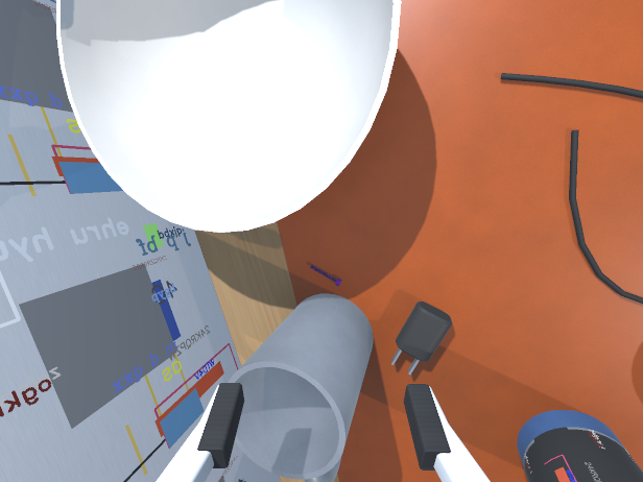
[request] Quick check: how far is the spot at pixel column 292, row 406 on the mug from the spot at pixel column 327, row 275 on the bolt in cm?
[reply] 8.8
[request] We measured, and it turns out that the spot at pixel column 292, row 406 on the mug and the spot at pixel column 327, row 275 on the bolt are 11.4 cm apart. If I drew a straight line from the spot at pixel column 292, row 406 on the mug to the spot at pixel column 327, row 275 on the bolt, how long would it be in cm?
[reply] 11.4
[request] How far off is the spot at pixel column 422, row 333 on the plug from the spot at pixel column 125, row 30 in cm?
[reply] 34.4
